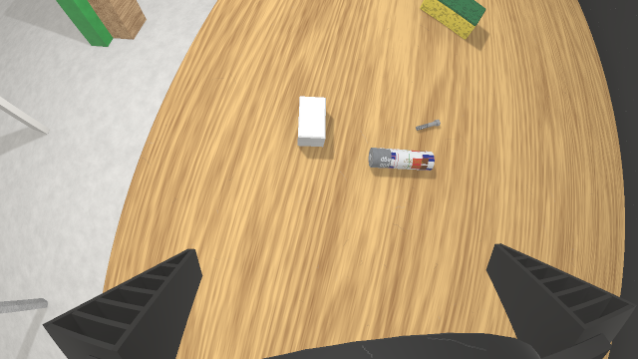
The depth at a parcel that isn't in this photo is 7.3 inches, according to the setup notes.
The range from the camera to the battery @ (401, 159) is 12 inches.
